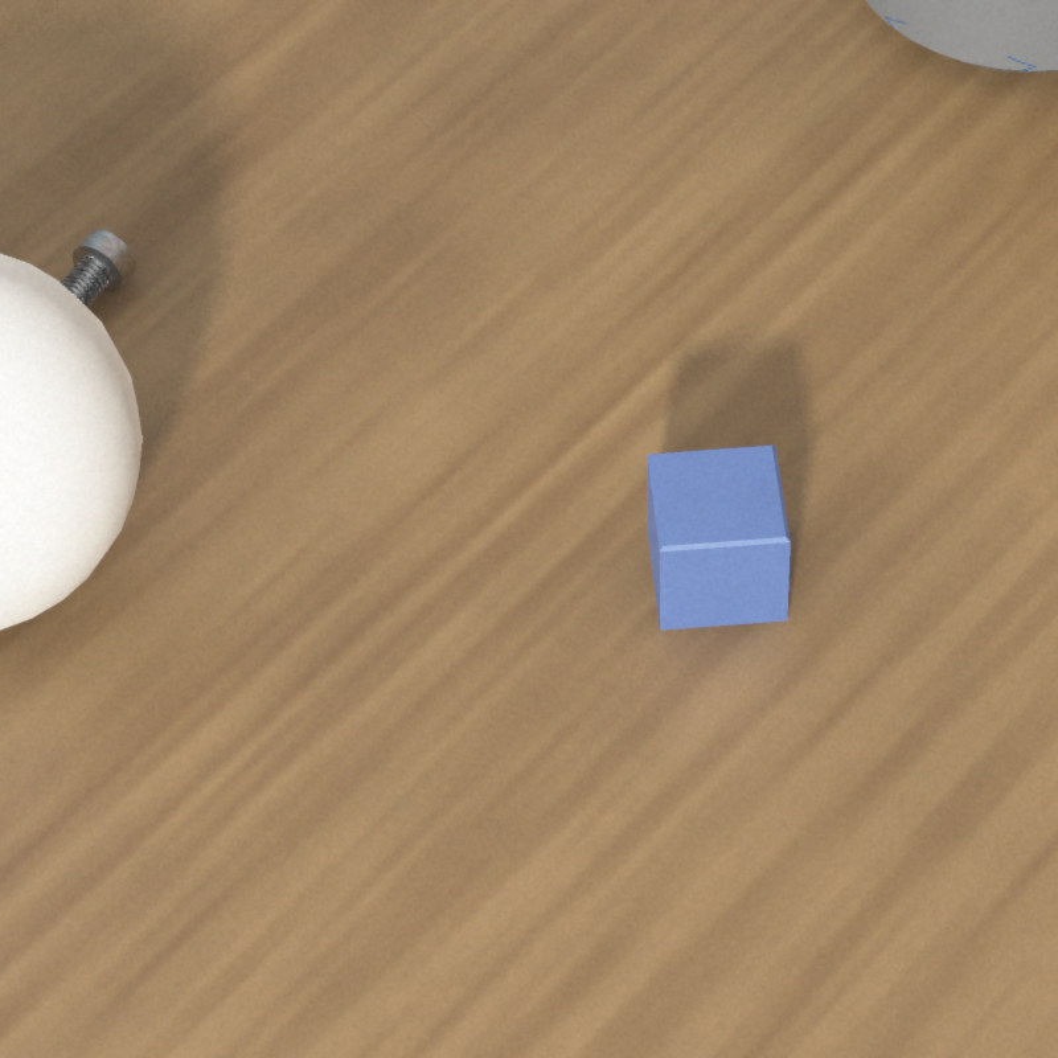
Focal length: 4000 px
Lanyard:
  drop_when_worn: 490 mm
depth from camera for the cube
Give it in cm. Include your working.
Physical size ≈ 2.0 cm
Edge pixels: (650, 542), (787, 532)
Apparent size = √((787 - 650)² + (542 - 532)²) = 137 px
Distance = focal length · physical size / apparent size = 4000 · 2.0 / 137 = 58.4 cm
